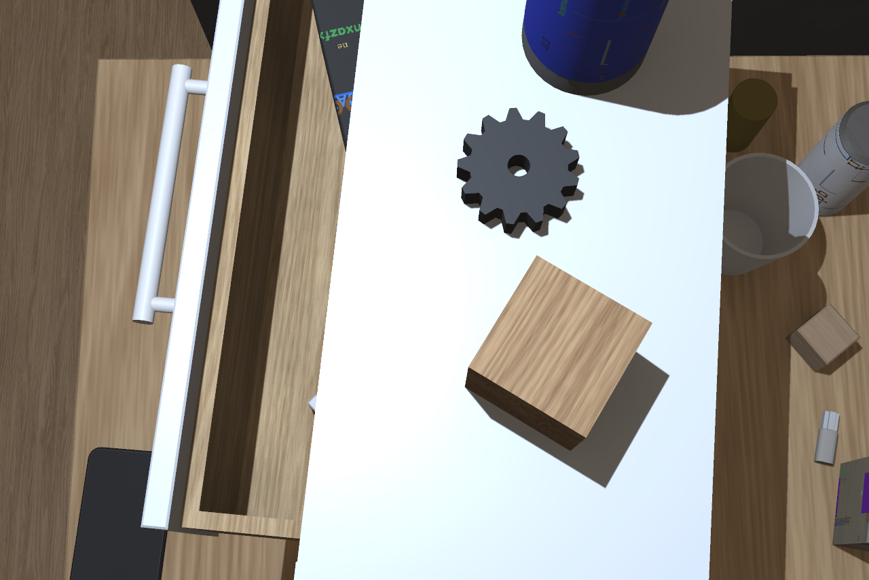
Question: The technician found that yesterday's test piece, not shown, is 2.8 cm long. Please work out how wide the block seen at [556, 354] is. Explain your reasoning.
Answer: Depth ≈ 46.1 cm
Edge pixels: (497, 320), (613, 388)
Span in pixels = √((613 − 497)² + (388 − 320)²) = 134 px
Focal length ≈ 1170 px
Physical span = depth × span in pixels ÷ focal length = 46.1 × 134 ÷ 1170 = 5.3 cm
